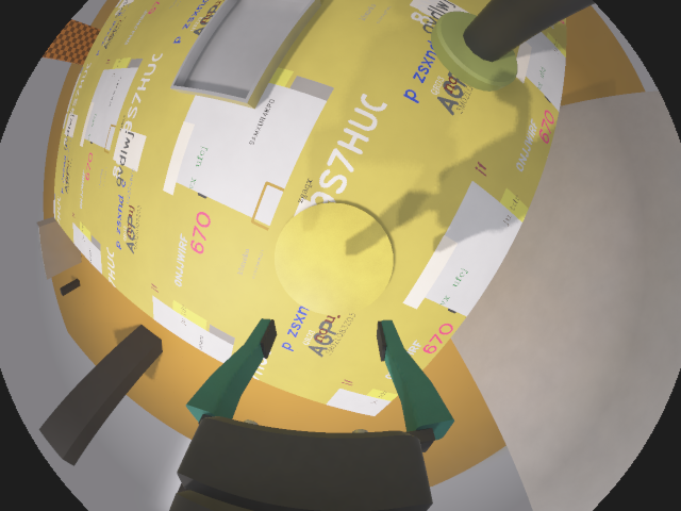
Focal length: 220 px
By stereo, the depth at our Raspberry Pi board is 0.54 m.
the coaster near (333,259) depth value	0.19 m
